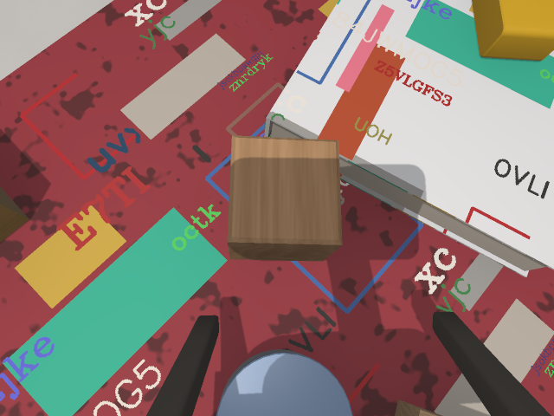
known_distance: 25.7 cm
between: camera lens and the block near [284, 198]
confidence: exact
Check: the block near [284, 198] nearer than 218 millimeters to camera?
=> no
